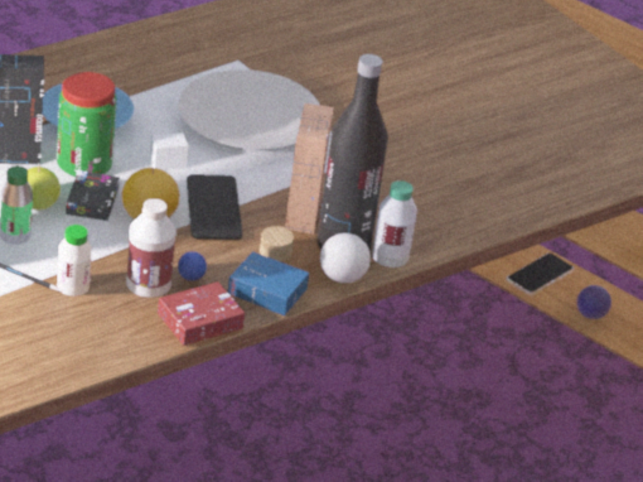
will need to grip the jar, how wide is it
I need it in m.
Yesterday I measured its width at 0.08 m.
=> 0.08 m
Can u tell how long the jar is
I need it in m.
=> around 0.14 m
